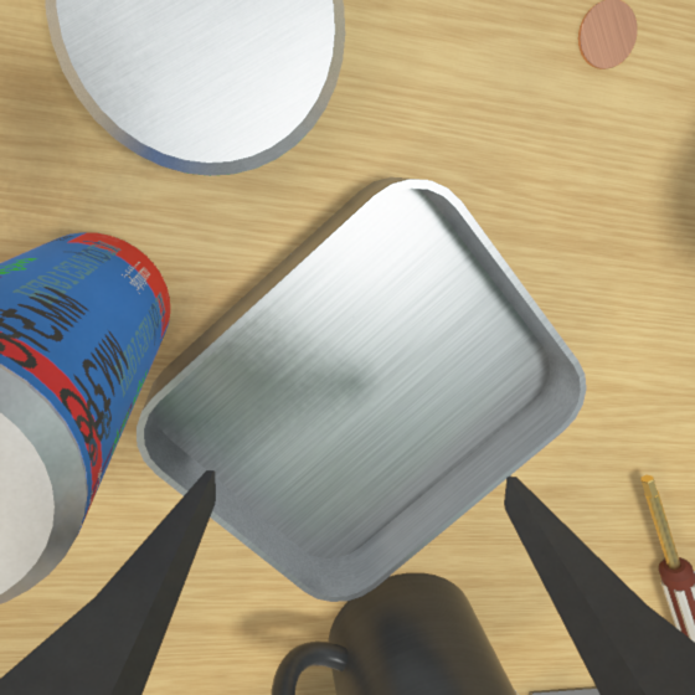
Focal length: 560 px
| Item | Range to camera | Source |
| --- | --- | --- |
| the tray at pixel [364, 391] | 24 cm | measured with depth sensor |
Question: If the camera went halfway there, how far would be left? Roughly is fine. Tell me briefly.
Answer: Going by the figure you gave, it's 12 cm.

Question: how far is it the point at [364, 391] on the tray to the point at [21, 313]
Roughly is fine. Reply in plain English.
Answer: Straight-line distance, the point at [364, 391] on the tray to the point at [21, 313]: 15 cm.

